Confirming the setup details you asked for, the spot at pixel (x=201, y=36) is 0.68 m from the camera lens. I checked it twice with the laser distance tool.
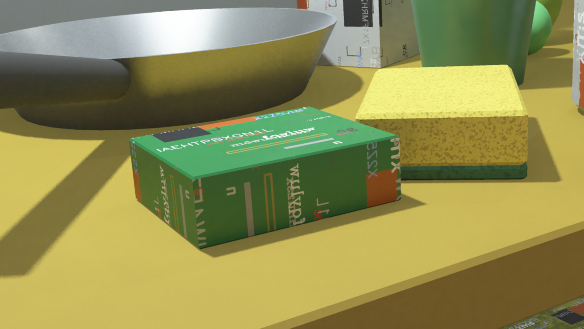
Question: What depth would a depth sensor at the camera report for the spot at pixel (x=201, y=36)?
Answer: The camera is 0.68 m from the spot at pixel (x=201, y=36).

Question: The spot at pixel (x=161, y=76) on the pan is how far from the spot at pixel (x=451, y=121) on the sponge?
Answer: Straight line: 0.18 m.

